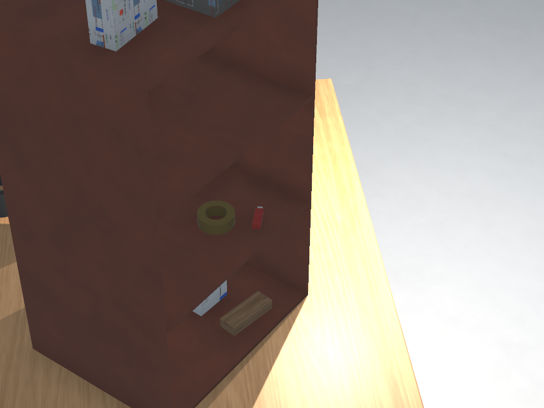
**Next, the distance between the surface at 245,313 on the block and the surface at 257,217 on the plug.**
0.18 m

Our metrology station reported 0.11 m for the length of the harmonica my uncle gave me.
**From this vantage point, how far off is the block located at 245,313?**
1.75 m

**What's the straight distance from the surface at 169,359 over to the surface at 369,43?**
2.12 m

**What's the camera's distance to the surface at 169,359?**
1.7 m

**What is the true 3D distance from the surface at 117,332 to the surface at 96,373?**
0.13 m

